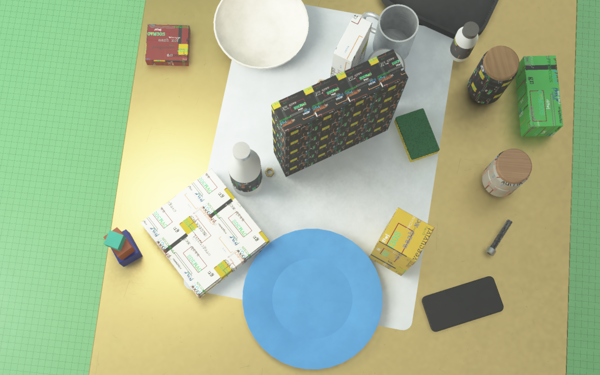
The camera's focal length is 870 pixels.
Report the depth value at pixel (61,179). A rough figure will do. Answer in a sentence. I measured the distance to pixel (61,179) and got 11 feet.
The camera is 11 feet from pixel (61,179).
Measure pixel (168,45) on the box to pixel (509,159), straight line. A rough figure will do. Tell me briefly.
3 feet
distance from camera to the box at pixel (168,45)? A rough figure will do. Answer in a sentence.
The depth is 8 feet.
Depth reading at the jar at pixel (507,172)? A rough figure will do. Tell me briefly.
7 feet.
